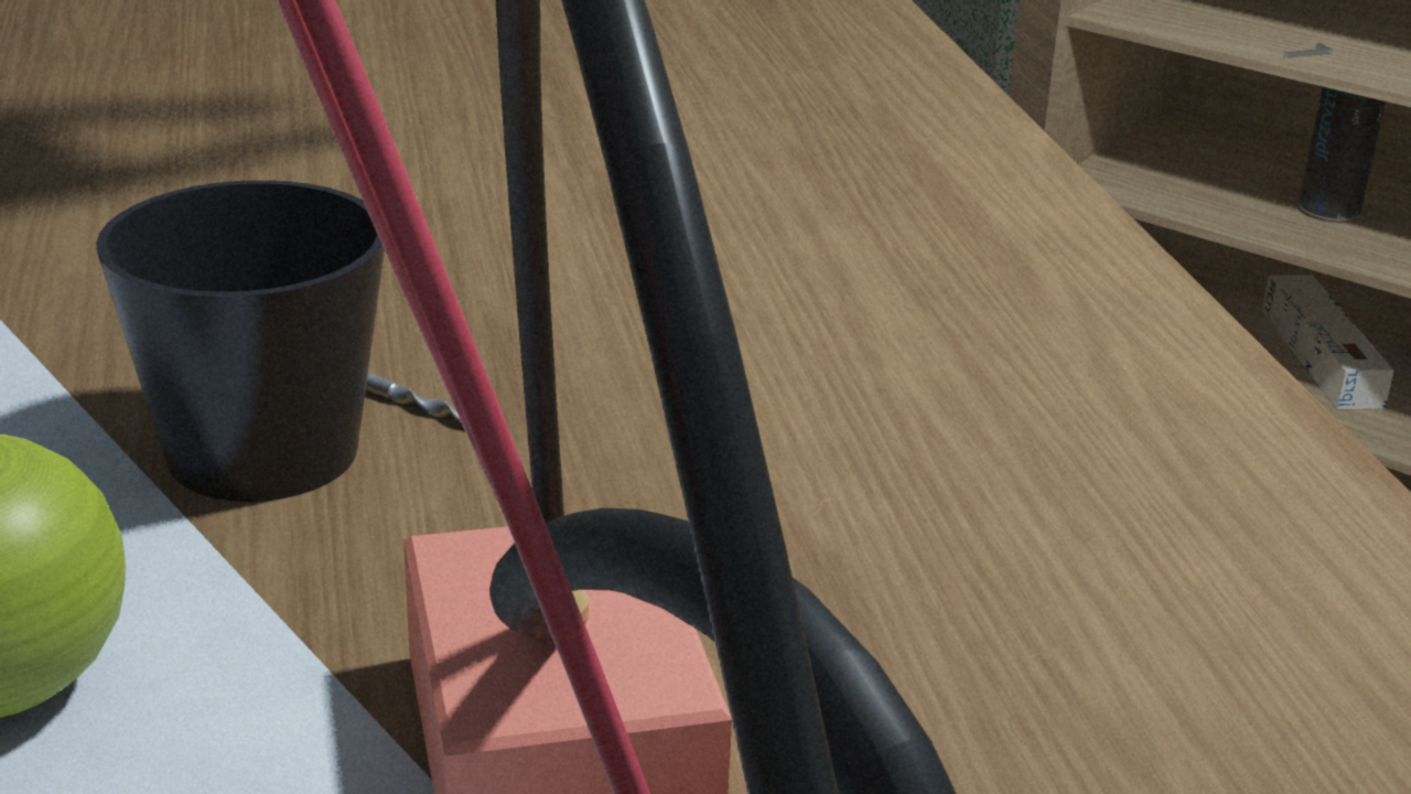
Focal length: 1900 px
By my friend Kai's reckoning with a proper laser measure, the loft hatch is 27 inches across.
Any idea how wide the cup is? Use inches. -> 3 inches
